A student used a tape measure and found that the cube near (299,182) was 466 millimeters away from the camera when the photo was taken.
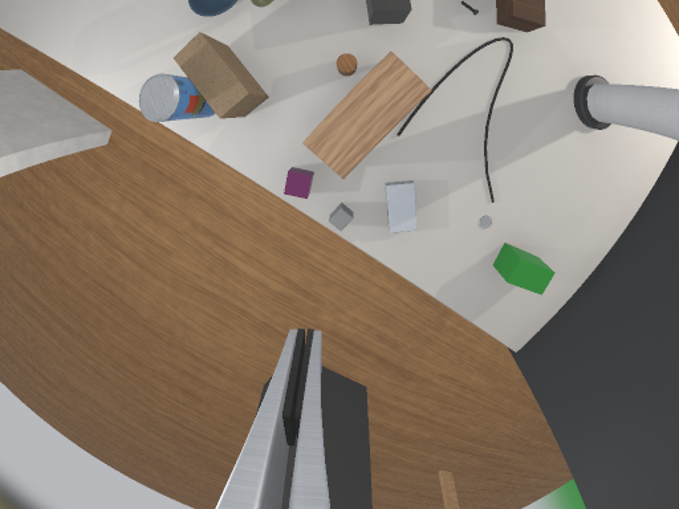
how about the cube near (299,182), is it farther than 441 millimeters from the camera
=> Yes
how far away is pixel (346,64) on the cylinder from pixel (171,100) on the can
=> 237 millimeters
